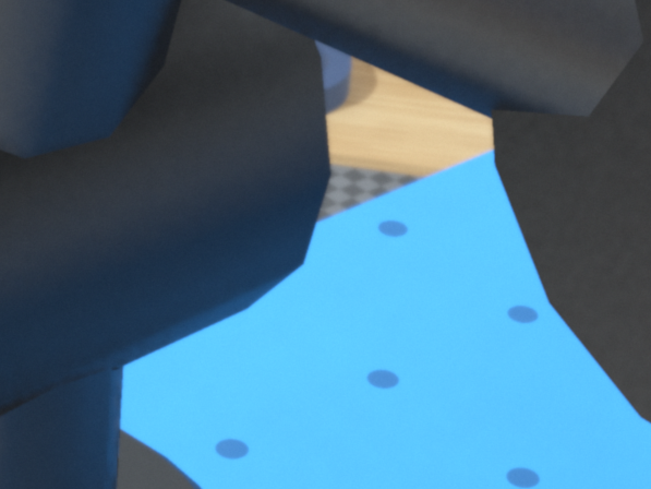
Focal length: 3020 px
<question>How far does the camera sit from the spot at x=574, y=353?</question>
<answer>Depth: 72 cm.</answer>
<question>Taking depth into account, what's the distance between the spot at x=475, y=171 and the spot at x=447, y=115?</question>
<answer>~151 cm</answer>
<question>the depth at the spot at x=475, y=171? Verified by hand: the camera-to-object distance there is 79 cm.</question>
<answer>Depth: 79 cm.</answer>
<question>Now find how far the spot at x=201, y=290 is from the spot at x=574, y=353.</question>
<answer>It comes to 21 cm.</answer>
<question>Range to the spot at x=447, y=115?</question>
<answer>That's 230 cm.</answer>
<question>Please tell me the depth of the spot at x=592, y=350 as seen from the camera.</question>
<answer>It's 44 cm away.</answer>
